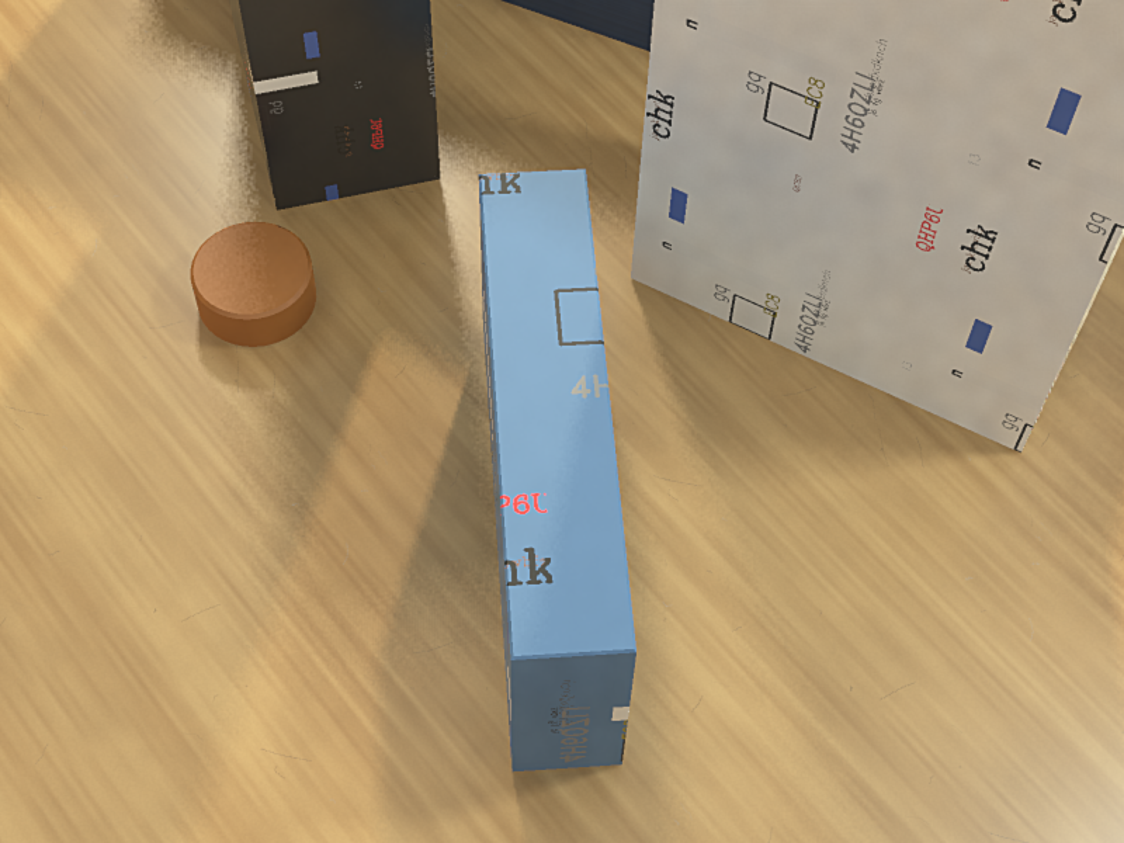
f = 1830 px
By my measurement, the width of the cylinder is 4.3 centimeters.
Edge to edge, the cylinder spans 4.3 centimeters.
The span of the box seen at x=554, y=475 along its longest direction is 19.2 centimeters.
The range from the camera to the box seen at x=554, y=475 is 54.2 centimeters.
